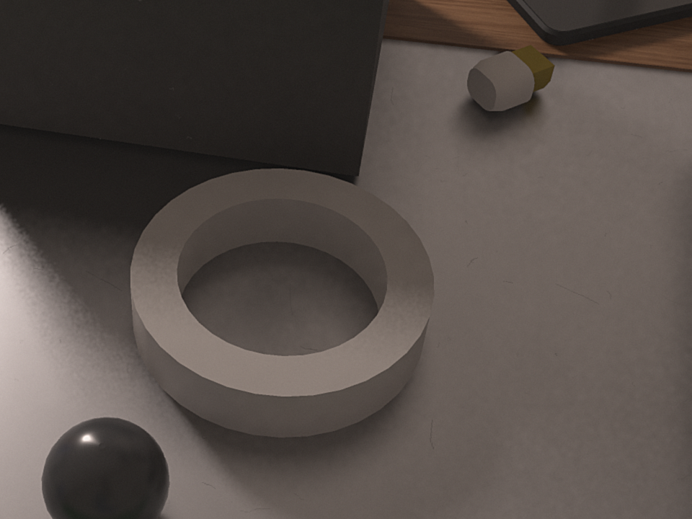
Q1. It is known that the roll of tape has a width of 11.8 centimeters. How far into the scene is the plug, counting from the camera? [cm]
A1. 56.4

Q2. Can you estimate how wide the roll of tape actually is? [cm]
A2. 11.8

